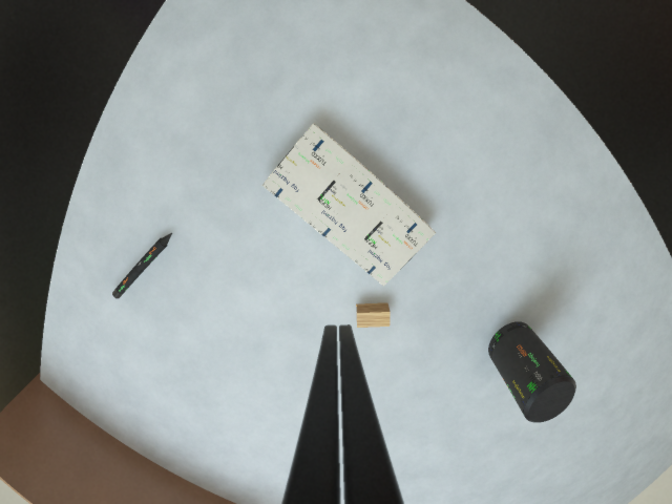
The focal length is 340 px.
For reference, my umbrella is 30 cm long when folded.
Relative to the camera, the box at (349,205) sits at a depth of 31 cm.
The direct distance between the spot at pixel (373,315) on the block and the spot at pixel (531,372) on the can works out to 18 cm.
